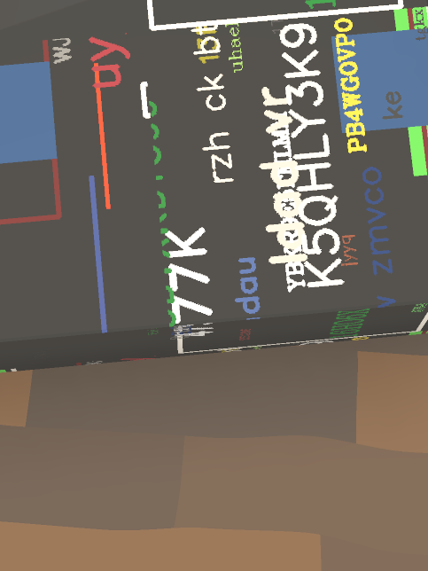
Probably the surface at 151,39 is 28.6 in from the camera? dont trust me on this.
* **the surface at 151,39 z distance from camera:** 23 in
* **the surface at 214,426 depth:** 24.4 in
